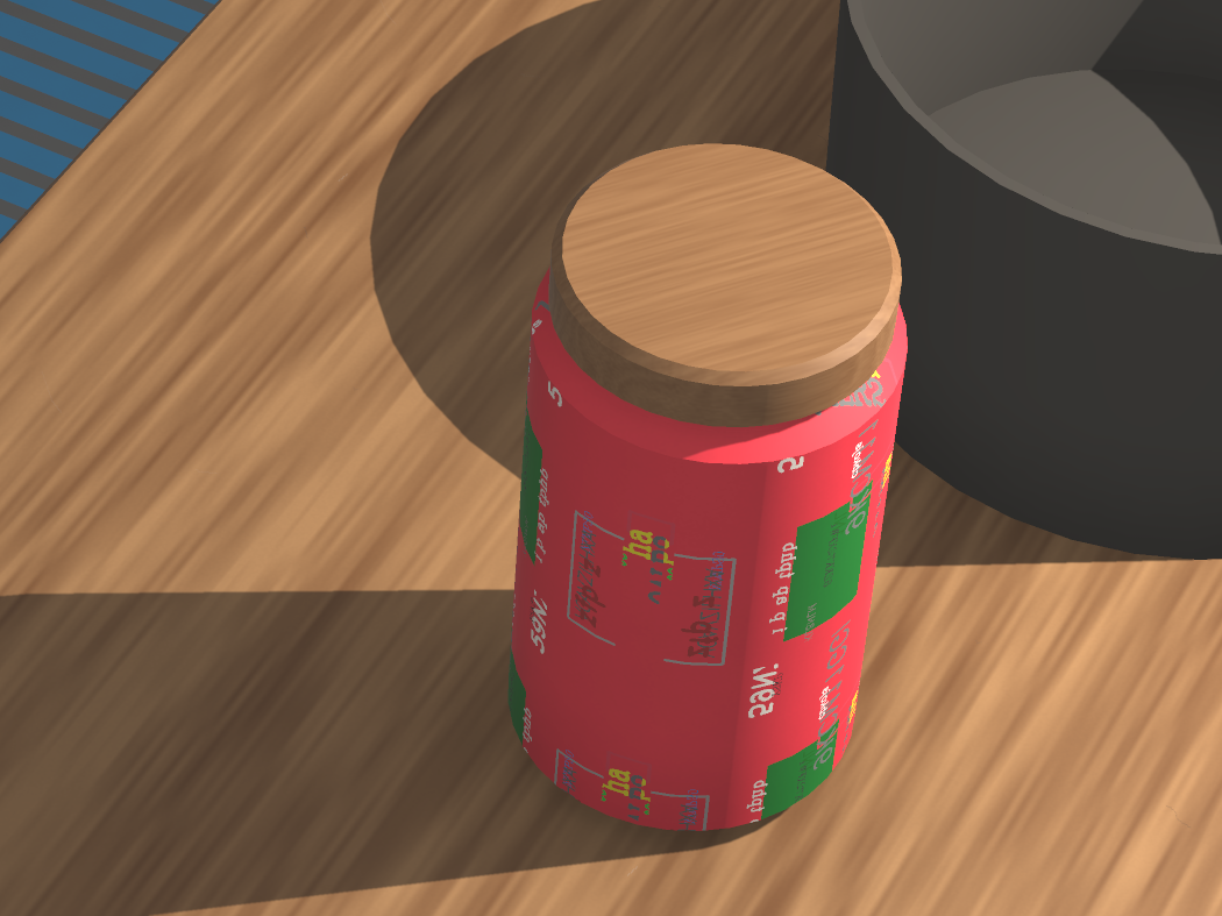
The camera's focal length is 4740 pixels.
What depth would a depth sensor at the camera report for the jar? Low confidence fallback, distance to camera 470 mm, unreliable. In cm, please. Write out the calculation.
Actual size ≈ 7.2 cm
Endpoints: (522, 475), (884, 499)
Size in pixels = √((884 - 522)² + (499 - 475)²) = 363 px
Depth = focal length × actual size / size in pixels = 4740 × 7.2 / 363 = 94.0 cm
